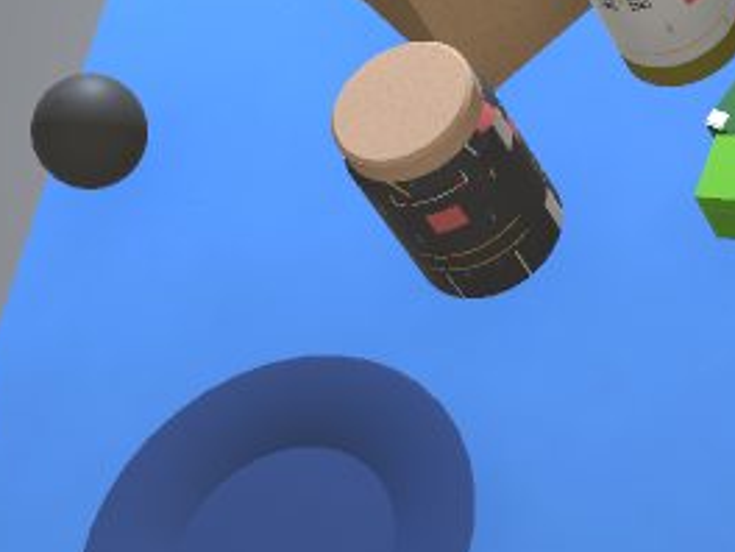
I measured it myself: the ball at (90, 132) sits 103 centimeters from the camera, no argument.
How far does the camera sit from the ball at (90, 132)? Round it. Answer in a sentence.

The depth is 103 centimeters.

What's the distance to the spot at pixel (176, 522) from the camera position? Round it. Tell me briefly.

Depth: 94 centimeters.

